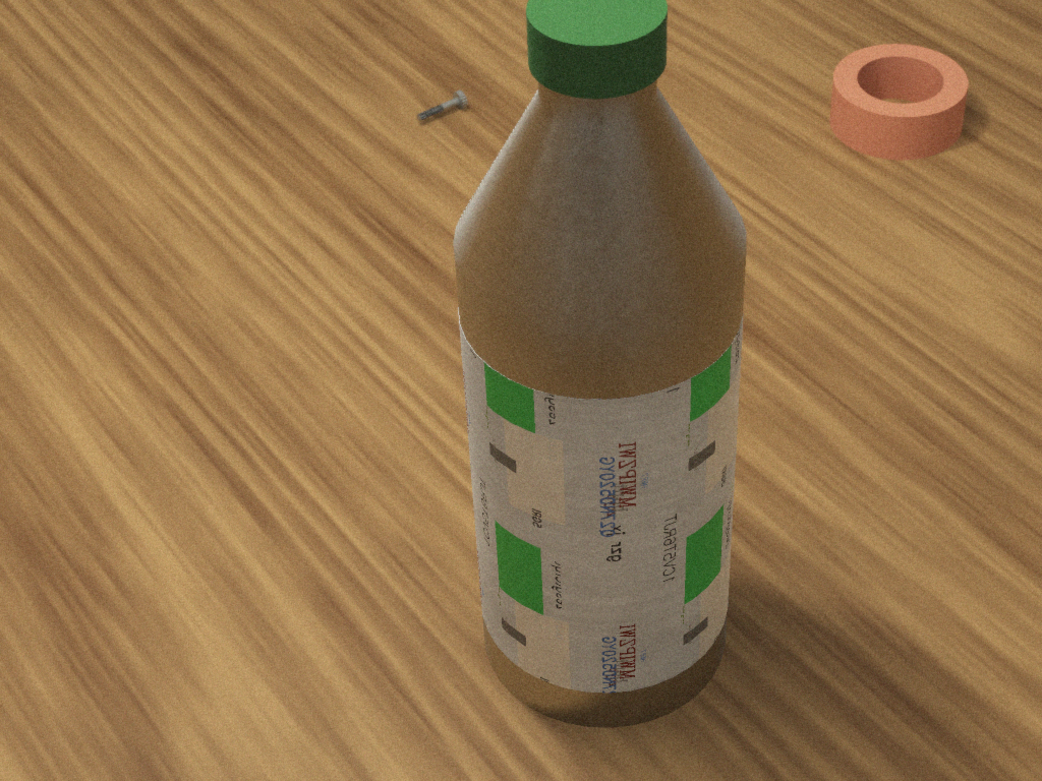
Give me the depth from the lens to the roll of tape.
The depth is 0.688 metres.
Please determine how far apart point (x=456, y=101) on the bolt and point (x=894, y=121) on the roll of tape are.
Approximately 0.167 metres.
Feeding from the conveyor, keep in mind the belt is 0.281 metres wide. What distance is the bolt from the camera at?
Around 0.73 metres.
